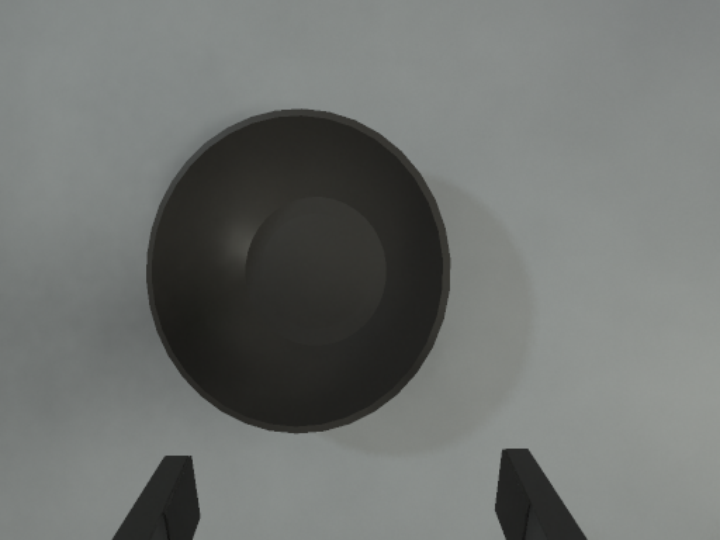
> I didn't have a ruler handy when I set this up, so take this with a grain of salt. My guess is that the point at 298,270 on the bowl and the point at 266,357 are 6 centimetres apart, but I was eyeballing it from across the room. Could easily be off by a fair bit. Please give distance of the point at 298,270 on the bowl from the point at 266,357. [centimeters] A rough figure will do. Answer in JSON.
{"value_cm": 5}
